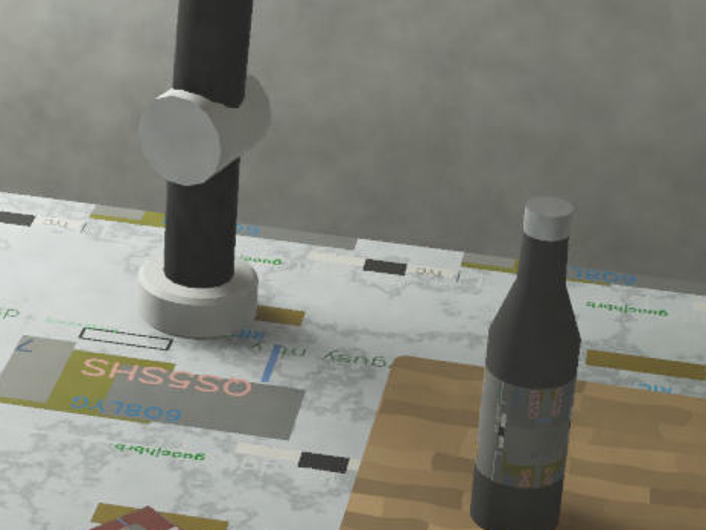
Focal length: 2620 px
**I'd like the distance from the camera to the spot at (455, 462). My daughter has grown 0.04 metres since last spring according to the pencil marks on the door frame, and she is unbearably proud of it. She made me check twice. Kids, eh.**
1.83 metres

